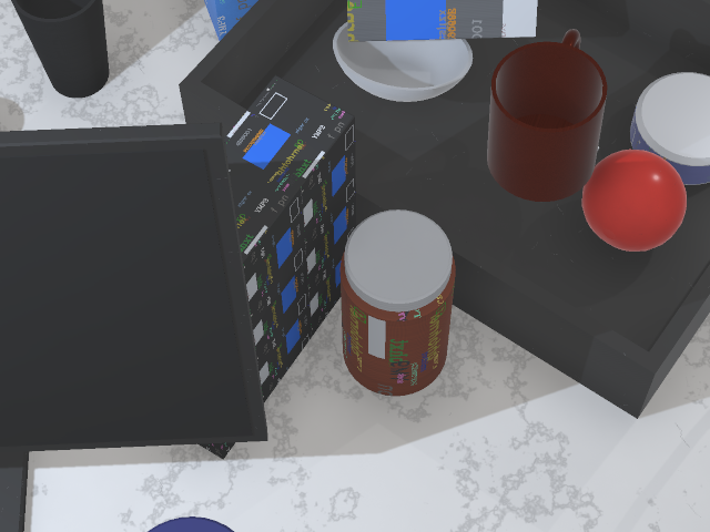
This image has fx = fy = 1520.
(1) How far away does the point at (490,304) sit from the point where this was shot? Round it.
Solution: 1.06 metres
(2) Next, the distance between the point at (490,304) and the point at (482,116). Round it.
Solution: 0.18 metres
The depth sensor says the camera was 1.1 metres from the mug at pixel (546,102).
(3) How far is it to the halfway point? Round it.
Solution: 0.55 metres
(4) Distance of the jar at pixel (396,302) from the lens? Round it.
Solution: 0.94 metres
